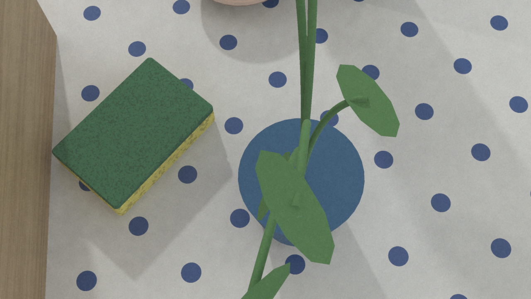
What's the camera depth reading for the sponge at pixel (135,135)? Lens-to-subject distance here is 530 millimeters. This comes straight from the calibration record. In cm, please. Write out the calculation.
Distance from the camera ≈ 53.0 cm (given)
No estimate is needed, so the answer is 53.0 cm.
